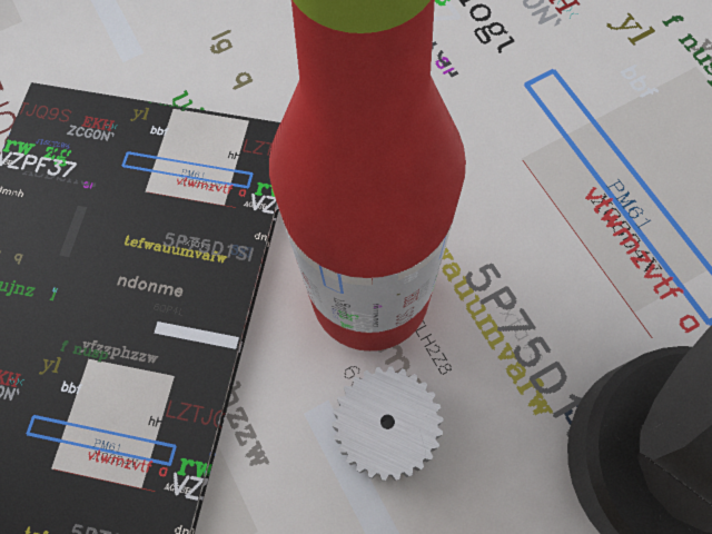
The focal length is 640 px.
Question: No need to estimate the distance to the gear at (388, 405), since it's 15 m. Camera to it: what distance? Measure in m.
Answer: Roughly 0.283 m. The 15 m figure must have the wrong number or unit.

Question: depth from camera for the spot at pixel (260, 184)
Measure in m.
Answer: 0.336 m

